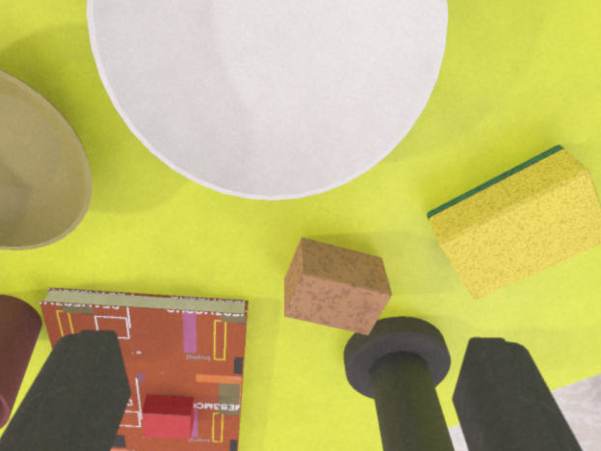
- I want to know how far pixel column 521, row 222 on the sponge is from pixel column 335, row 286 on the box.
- 12.4 centimeters.
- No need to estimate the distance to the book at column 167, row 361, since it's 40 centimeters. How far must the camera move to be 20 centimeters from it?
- 20 centimeters.
